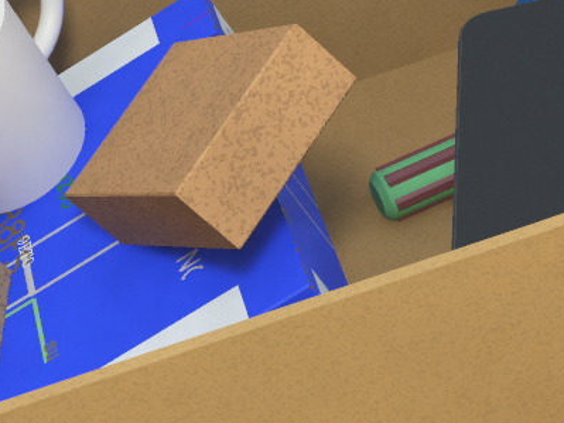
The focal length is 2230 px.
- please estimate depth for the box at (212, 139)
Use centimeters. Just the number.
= 78.6
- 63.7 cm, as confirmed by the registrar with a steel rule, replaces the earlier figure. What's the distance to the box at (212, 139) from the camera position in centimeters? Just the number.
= 63.7
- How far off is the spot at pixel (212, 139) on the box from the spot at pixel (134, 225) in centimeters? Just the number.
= 6.1
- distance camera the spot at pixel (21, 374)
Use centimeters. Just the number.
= 69.9
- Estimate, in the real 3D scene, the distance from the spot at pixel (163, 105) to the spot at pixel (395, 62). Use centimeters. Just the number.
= 19.6
